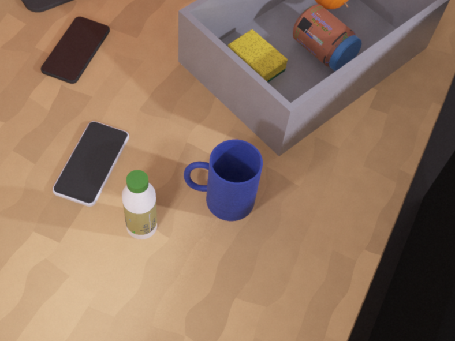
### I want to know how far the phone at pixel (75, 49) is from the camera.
114.8 centimetres

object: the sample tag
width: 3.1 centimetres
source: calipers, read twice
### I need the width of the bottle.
4.5 centimetres

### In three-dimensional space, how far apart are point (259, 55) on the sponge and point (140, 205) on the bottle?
39.5 centimetres

